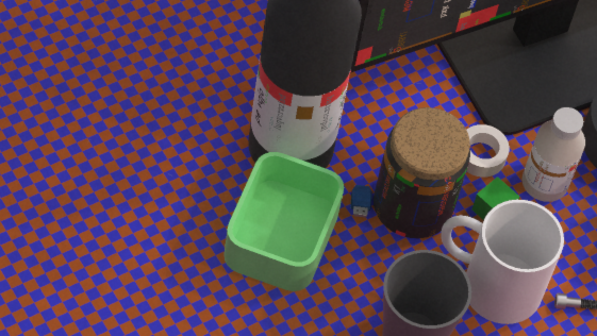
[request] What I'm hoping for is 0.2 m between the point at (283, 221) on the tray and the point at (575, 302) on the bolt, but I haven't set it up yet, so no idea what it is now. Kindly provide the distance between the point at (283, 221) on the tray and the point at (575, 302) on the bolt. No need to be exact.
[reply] 0.3 m
